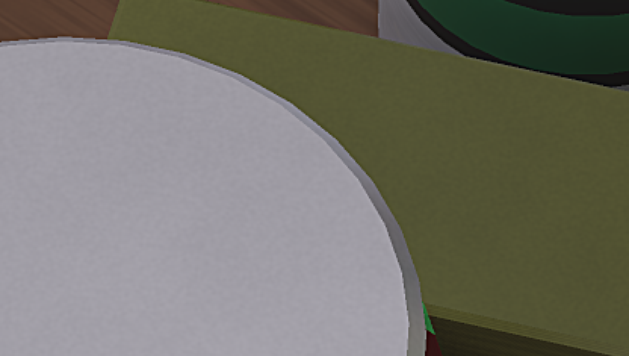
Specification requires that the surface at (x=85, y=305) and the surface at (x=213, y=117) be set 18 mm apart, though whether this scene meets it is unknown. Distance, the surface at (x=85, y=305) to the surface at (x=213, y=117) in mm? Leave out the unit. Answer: 29
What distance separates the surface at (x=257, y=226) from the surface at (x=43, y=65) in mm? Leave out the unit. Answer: 33
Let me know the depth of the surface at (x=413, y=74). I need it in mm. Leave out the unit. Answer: 753
